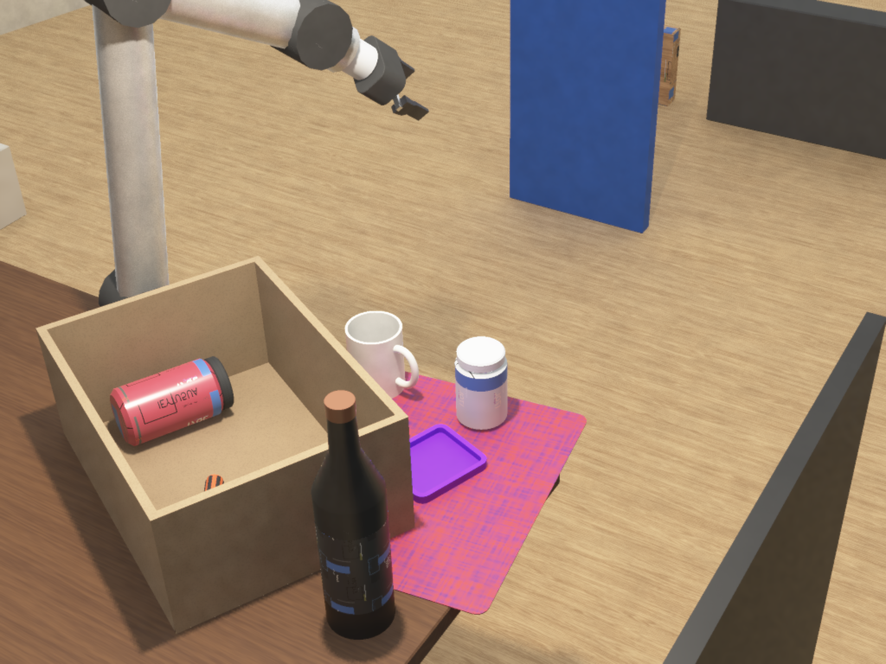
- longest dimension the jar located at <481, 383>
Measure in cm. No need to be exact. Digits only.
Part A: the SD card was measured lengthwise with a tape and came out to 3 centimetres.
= 12
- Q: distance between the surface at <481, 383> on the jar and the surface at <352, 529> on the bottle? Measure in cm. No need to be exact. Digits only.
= 37
